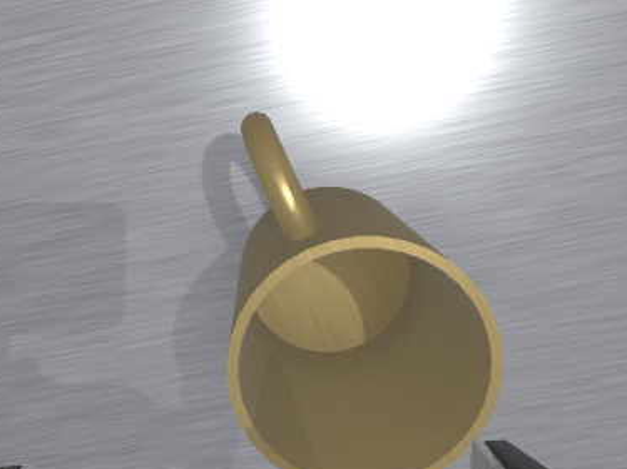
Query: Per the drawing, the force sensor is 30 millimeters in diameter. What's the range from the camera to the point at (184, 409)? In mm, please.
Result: It's 281 millimeters away.
